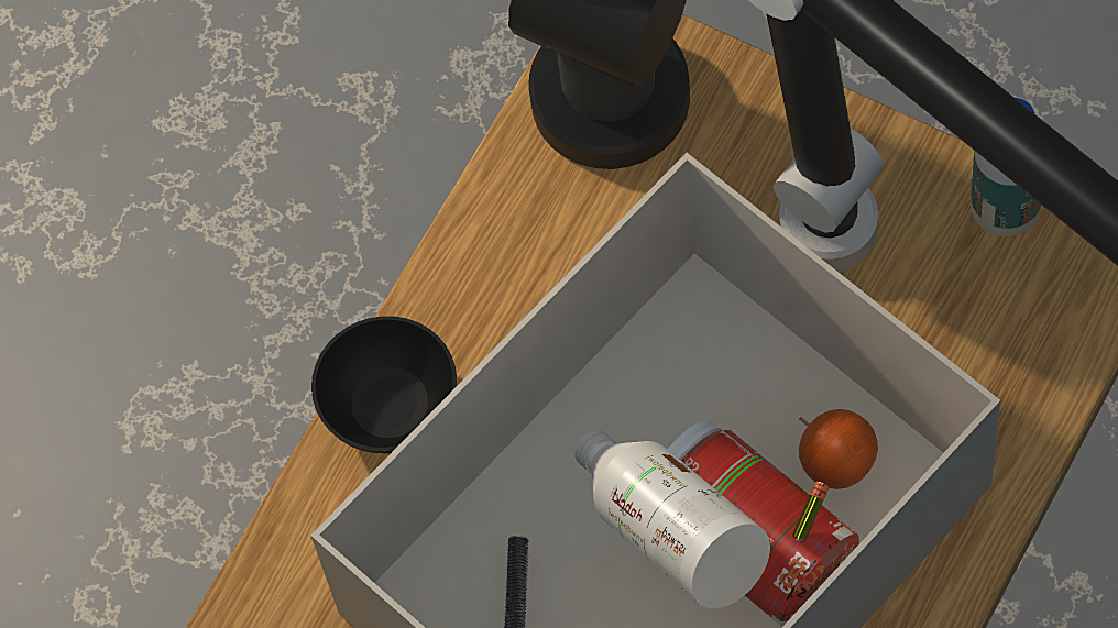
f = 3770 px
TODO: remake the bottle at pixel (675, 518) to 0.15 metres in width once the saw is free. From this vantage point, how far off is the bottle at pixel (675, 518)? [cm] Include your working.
True span ~ 6.7 cm
Edge pixels: (637, 548), (698, 476)
Apparent span = sqrt((698 - 637)**2 + (548 - 476)**2) = 94 px
Distance from the camera = focal length * true span / apparent span = 3770 * 6.7 / 94 = 268.7 cm
